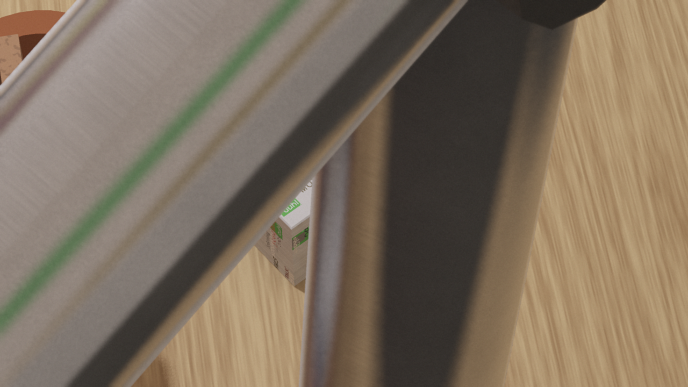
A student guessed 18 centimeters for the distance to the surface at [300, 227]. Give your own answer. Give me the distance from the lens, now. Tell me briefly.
The surface at [300, 227] sits 125.6 centimeters from the camera.
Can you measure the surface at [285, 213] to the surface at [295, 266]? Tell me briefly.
From the surface at [285, 213] to the surface at [295, 266] it is 4.2 centimeters.
